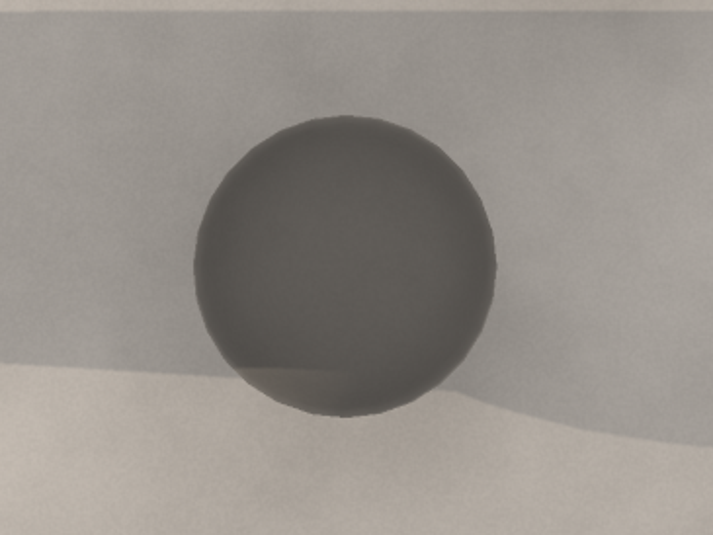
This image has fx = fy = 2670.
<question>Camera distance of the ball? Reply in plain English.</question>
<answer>That's 48 cm.</answer>
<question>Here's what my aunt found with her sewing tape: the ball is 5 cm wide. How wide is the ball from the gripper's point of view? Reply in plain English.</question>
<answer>That's given as 5 cm.</answer>
